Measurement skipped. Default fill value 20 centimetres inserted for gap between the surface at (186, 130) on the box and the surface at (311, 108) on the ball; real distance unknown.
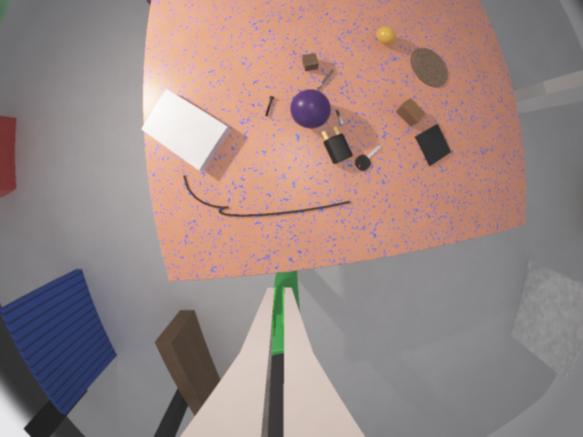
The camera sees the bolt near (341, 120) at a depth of 38.8 centimetres.
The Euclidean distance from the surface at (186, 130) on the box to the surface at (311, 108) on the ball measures 21.7 centimetres.
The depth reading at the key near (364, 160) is 40.4 centimetres.
